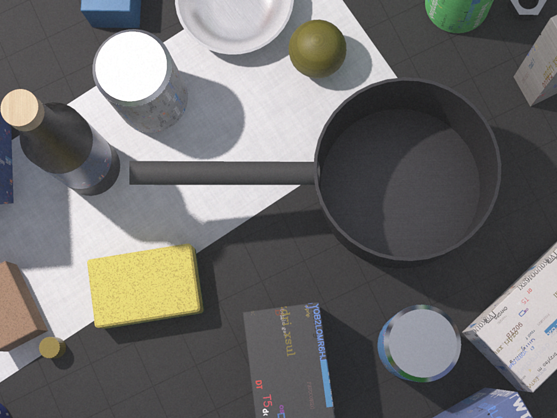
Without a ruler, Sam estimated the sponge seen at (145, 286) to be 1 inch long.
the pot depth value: 38.1 inches.
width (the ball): 2.2 inches.
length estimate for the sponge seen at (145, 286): 4.2 inches.
